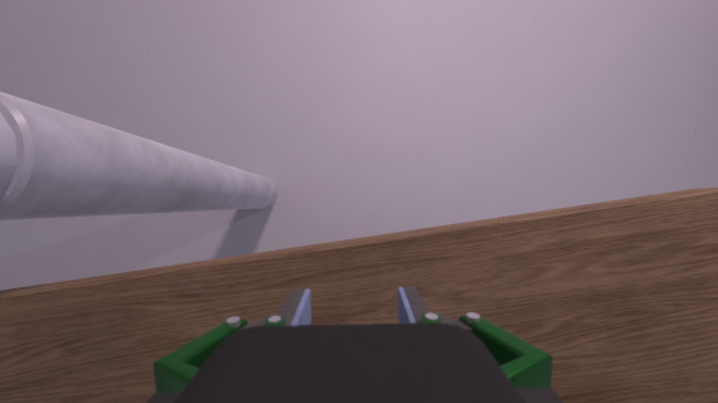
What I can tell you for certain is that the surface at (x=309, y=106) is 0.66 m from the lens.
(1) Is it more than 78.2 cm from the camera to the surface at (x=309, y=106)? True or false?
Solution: False.
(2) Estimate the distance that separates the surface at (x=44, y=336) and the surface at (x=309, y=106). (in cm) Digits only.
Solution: 57.8
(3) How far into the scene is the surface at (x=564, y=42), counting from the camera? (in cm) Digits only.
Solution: 68.3
